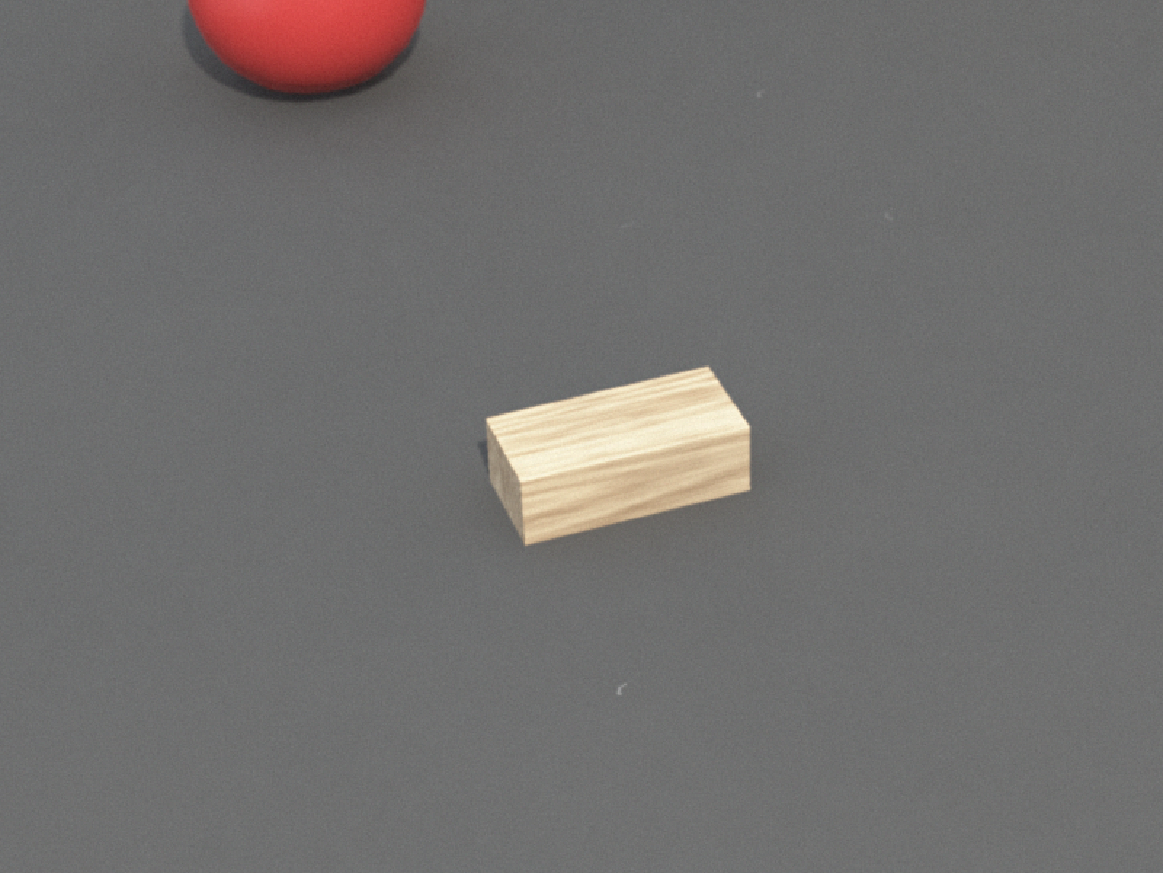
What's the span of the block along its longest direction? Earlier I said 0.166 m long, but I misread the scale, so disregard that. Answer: 0.055 m.
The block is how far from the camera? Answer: 0.581 m.
